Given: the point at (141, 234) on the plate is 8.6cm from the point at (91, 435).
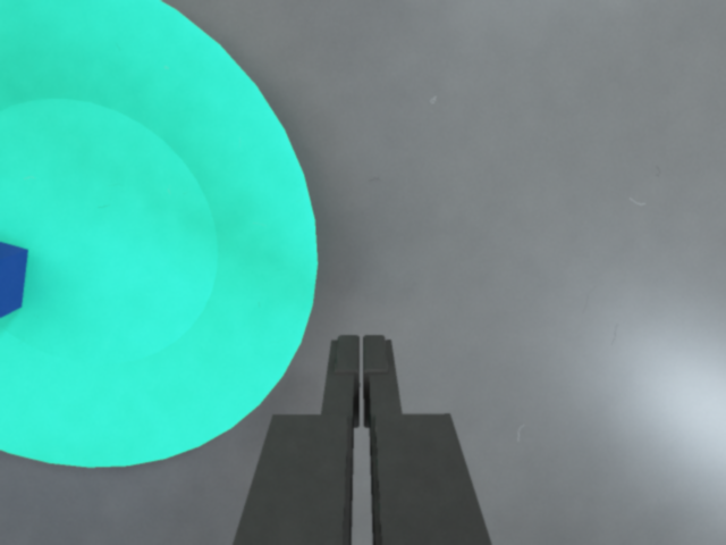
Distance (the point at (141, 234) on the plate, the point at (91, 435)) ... 8.6cm
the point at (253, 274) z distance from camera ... 17.3cm
